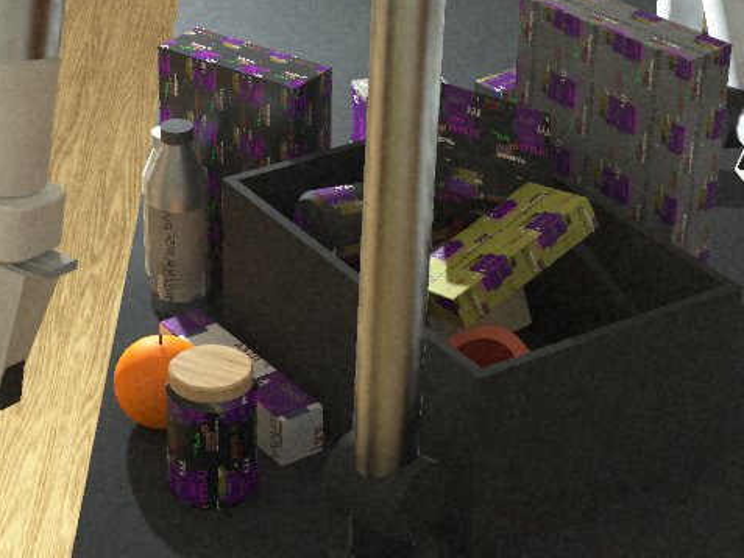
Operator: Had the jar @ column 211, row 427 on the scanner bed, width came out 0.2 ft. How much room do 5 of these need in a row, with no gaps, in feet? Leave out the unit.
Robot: 1
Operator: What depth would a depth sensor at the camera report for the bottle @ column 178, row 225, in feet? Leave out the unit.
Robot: 5.5
